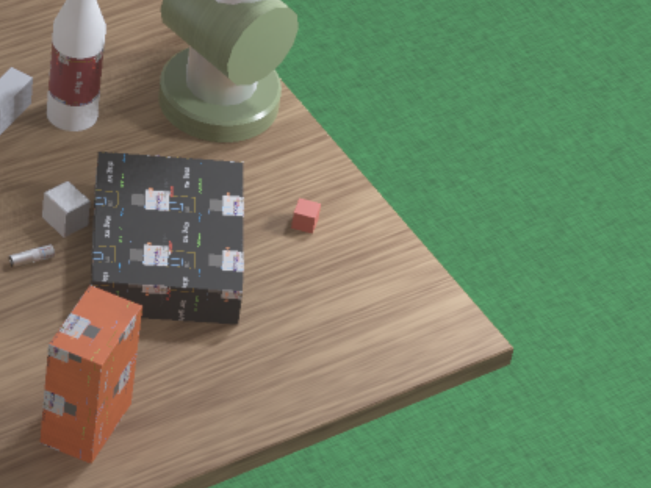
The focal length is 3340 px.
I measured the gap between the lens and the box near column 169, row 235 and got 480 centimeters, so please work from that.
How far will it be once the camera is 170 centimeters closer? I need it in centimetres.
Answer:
310 centimeters
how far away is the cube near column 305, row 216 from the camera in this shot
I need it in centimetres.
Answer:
491 centimeters
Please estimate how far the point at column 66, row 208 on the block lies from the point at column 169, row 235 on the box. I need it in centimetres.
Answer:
16 centimeters
